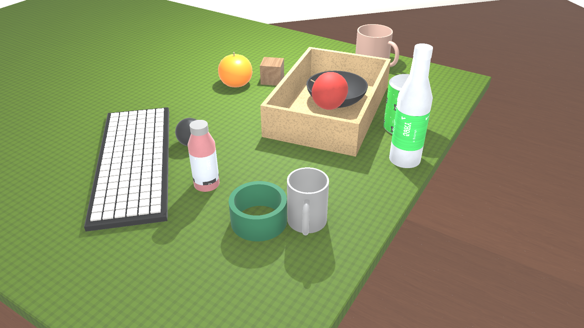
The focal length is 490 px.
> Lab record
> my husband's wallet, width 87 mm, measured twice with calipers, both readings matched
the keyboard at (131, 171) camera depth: 898 mm
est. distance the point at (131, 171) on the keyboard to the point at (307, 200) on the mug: 354 mm
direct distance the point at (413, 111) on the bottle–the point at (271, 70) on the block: 429 mm
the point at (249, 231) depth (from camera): 769 mm
